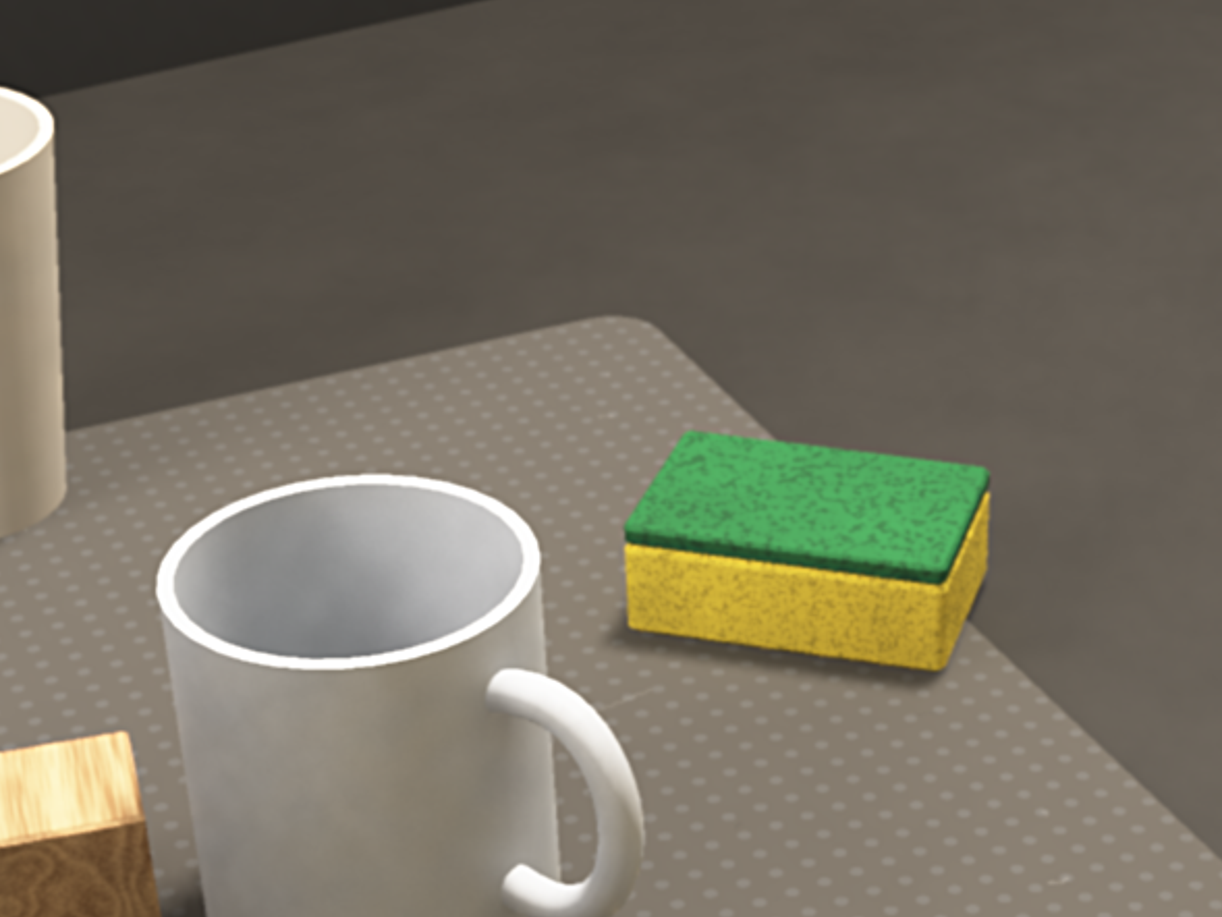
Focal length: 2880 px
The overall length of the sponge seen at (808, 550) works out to 10.2 cm.
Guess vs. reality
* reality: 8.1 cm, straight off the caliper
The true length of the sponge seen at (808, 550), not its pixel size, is 8.1 cm.
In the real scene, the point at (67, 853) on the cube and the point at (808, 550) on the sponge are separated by 16.9 cm, point to point.
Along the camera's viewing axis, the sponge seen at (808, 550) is 61.6 cm out.
